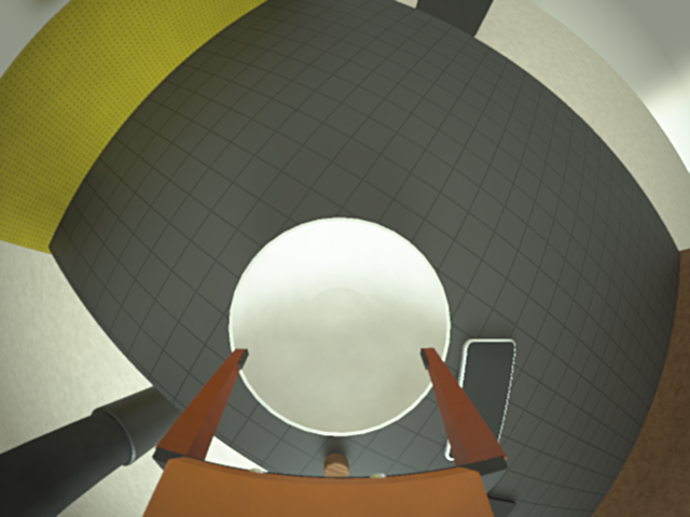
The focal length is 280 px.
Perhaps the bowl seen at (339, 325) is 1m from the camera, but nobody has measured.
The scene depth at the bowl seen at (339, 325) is 0.278m.
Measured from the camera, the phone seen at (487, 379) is 0.271m away.
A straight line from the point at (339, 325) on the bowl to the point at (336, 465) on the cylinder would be 0.155m long.
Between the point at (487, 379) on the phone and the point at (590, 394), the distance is 0.235m.
